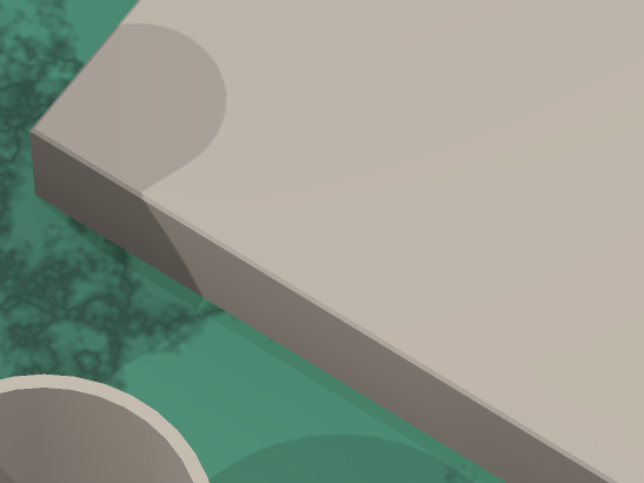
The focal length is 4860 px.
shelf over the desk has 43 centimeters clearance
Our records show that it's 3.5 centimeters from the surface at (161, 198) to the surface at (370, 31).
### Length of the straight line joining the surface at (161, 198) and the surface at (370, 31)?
3.5 centimeters

